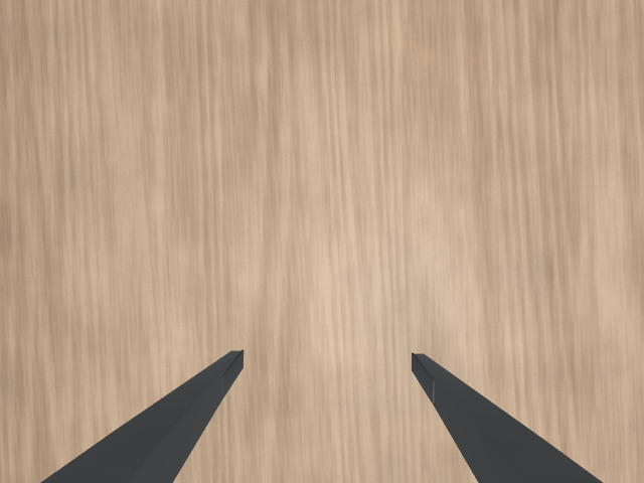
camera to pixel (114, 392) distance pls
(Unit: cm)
Roughly 14.7 cm from the viewpoint.
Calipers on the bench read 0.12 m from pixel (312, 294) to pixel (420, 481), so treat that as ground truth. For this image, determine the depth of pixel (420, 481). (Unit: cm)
13.9 cm from the camera.
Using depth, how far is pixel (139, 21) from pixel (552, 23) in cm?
22.8 cm
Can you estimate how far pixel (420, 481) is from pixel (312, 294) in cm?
It comes to 12 cm.
